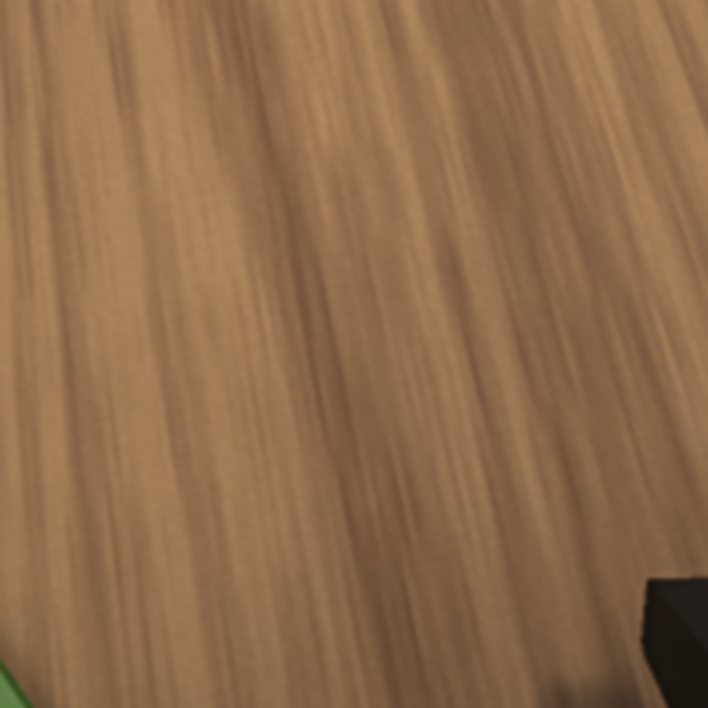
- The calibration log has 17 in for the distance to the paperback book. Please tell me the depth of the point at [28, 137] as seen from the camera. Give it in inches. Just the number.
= 5.8
